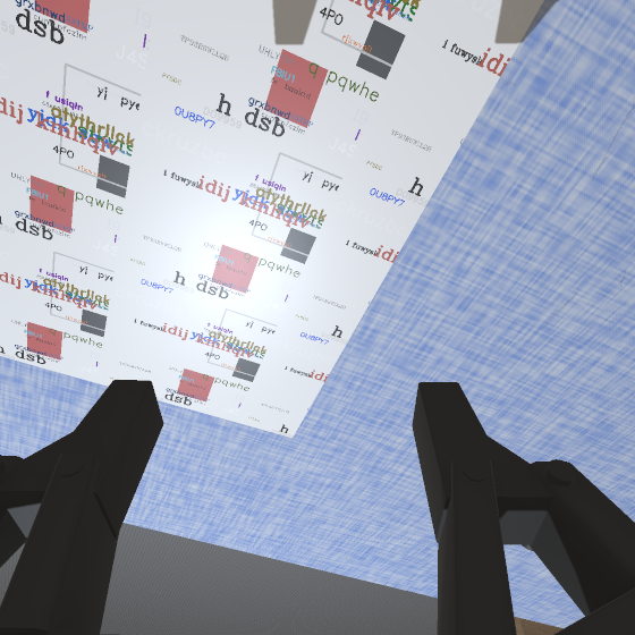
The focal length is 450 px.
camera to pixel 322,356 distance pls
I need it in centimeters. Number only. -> 25
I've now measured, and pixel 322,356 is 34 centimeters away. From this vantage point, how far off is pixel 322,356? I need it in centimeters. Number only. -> 34
